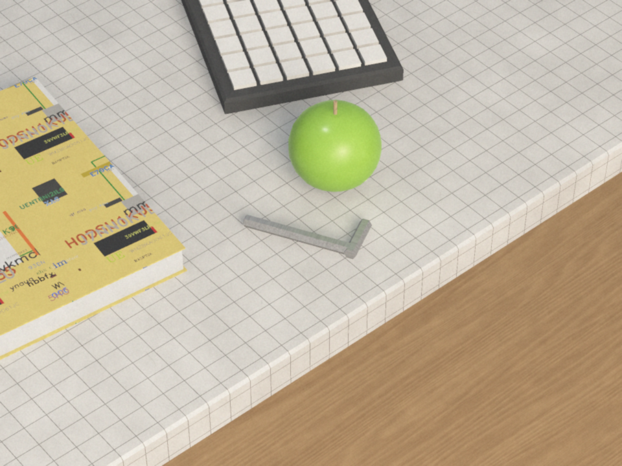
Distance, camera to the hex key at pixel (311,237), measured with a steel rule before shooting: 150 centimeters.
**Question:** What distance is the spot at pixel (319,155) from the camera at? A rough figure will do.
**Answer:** The camera is 150 centimeters from the spot at pixel (319,155).

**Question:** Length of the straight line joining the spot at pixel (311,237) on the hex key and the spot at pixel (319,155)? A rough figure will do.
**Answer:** It comes to 7 centimeters.

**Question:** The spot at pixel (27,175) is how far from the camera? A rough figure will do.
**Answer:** It's 153 centimeters away.

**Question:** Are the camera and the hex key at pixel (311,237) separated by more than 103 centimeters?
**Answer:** yes

